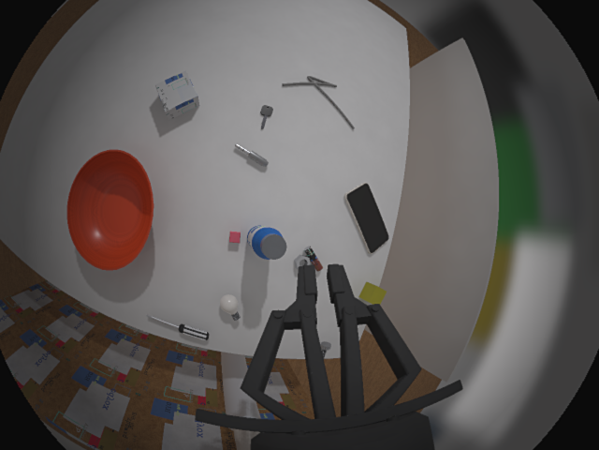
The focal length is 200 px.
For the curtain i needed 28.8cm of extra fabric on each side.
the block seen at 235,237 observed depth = 31.3cm
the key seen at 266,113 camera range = 33.3cm
